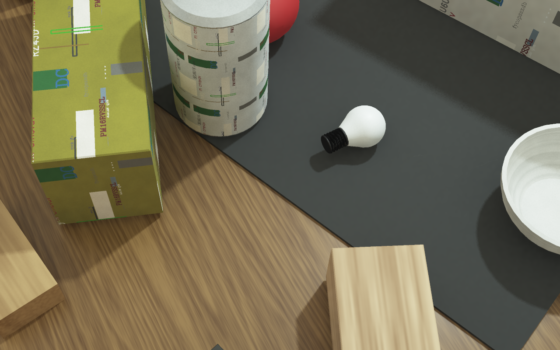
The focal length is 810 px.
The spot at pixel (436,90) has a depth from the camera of 591 millimetres.
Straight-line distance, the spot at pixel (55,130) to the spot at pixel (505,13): 333 millimetres.
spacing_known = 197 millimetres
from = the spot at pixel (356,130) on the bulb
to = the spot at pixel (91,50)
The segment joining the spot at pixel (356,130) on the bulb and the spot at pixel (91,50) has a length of 197 millimetres.
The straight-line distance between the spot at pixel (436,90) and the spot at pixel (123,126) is 262 millimetres.
